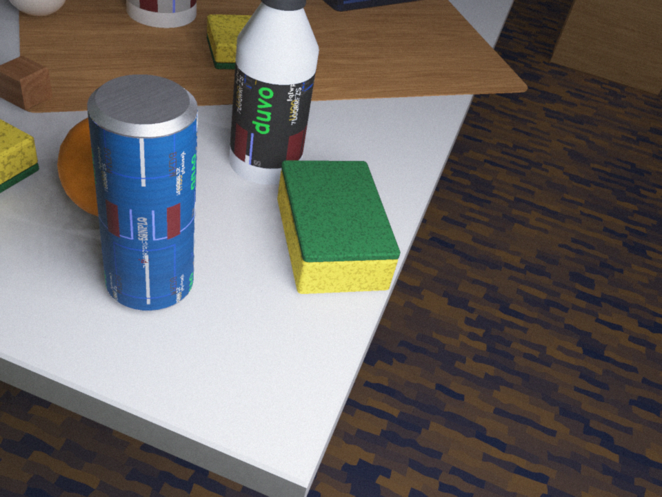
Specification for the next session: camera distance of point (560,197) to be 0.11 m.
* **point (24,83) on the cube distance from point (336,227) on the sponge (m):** 0.272
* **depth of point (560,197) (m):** 1.718
